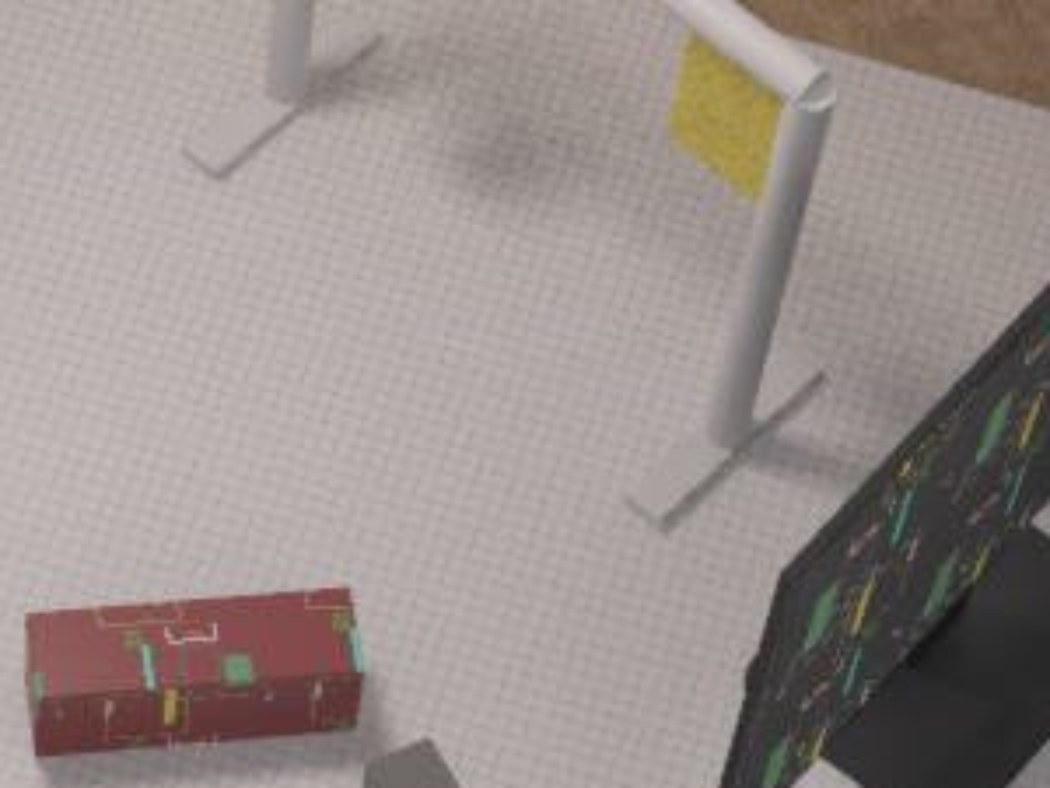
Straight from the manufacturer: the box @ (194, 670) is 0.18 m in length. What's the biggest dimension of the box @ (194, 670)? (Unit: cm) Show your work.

Physical size = 18.0 cm (given)
Answer: 18.0 cm
